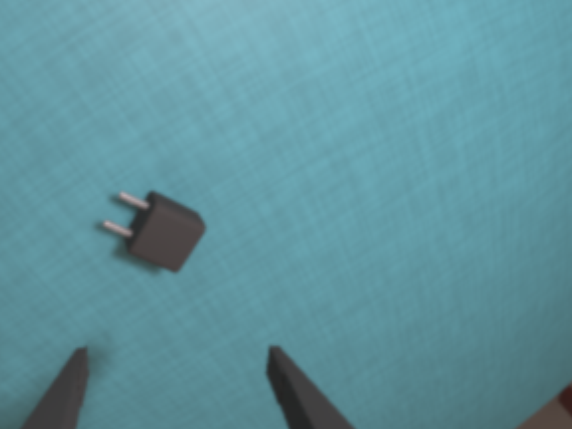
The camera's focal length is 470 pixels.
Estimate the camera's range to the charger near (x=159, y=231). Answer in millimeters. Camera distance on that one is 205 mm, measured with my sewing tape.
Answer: 205 mm
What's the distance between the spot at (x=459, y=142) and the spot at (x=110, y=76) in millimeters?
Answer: 206 mm
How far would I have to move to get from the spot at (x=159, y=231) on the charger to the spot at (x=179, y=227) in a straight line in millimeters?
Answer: 9 mm
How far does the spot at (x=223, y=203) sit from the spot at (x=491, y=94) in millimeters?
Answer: 185 mm
